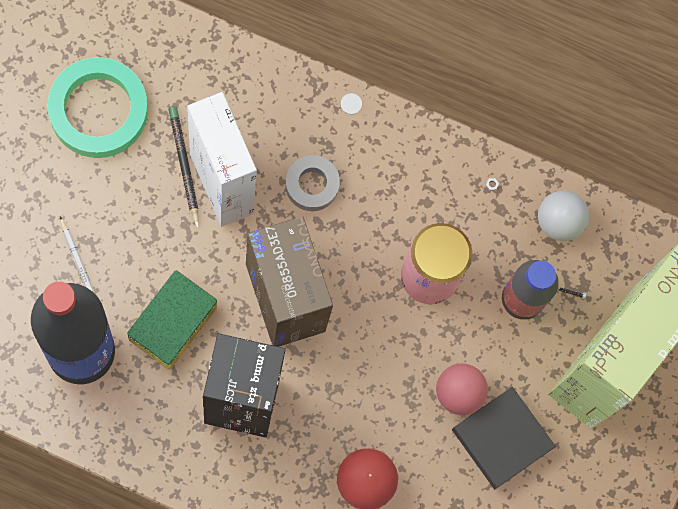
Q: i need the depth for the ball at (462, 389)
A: 2.06m.
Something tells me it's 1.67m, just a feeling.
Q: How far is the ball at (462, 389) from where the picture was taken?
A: 2.06m.
